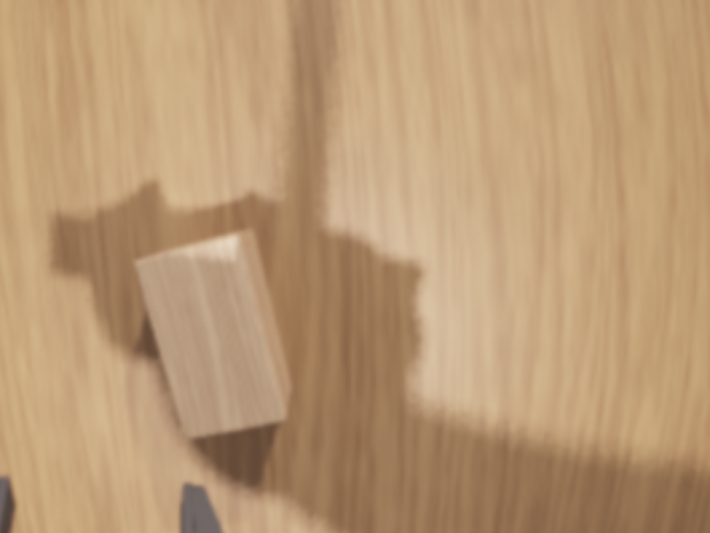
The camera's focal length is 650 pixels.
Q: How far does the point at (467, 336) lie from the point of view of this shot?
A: 0.31 m
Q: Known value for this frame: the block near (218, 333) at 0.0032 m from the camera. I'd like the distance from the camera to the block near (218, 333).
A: That 0.0032 m doesn't fit this picture. I'd estimate 0.251 m.
